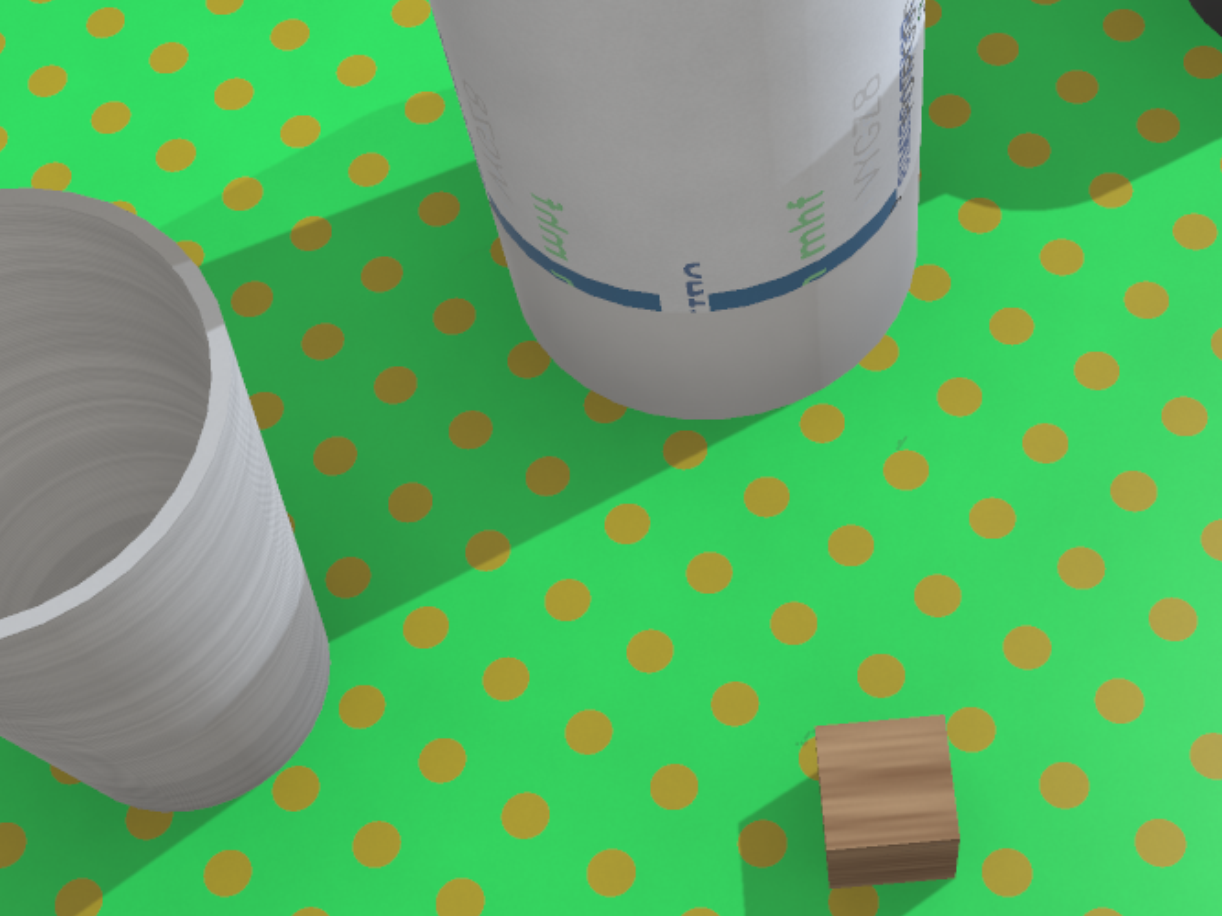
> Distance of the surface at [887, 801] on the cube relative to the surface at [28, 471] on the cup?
6.6 inches
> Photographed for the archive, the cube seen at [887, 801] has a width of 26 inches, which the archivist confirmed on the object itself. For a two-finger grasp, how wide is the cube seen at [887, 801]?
Roughly 0.9 inches. The 26 inches figure must have the wrong number or unit.
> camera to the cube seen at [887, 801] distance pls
13.5 inches
